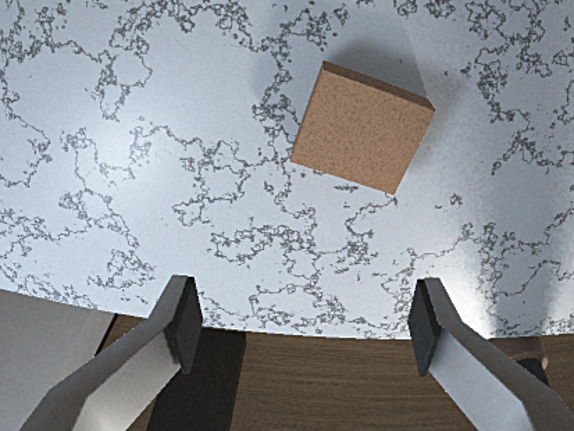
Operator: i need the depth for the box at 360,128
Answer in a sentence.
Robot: The box at 360,128 sits about 30.6 cm away.
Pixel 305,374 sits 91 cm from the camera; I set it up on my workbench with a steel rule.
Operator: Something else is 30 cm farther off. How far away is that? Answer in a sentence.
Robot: That comes to 121 cm.
